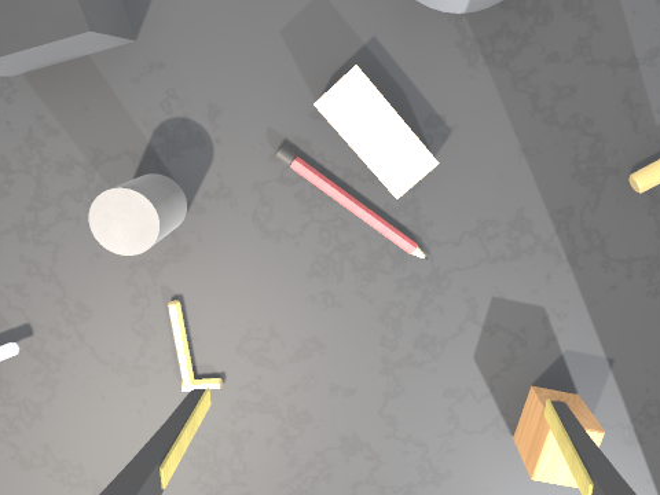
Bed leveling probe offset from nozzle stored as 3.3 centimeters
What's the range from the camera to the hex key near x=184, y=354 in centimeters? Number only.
33.3
